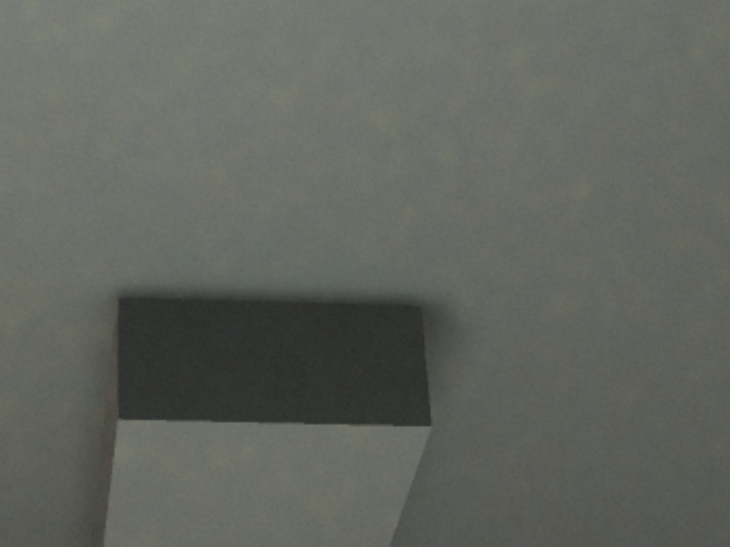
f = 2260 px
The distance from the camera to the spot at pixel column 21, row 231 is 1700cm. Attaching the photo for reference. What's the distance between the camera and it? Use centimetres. 1700cm can't be right. It looks like about 38.6cm.
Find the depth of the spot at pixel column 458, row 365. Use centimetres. 43.2cm
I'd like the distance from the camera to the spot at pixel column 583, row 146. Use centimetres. 37.6cm
